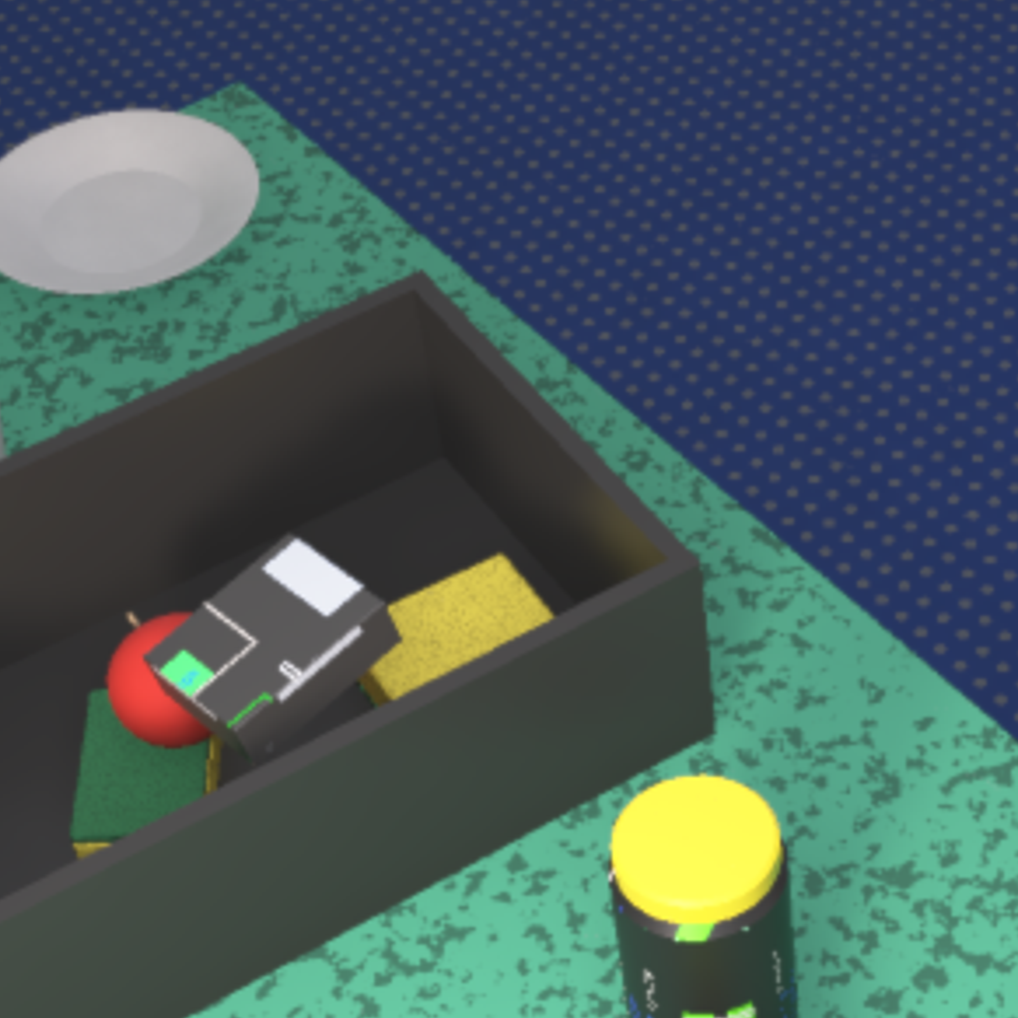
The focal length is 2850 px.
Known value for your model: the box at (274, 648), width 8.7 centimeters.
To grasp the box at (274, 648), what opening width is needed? 8.7 centimeters
